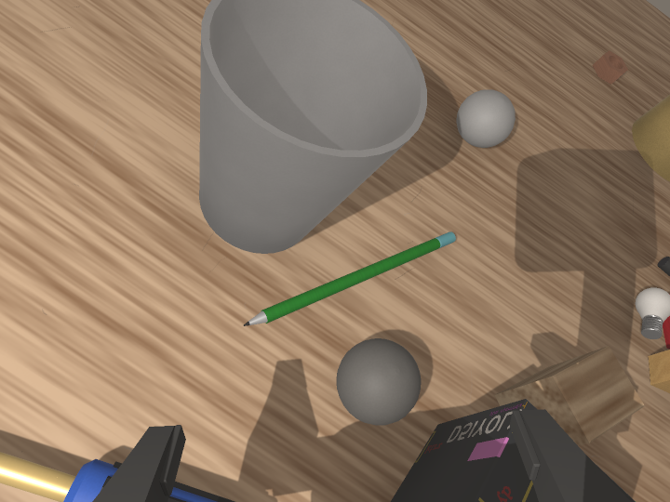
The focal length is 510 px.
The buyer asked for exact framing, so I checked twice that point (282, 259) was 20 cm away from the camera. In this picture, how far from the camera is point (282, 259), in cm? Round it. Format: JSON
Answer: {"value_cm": 20}
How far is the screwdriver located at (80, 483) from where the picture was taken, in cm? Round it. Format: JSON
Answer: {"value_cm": 13}
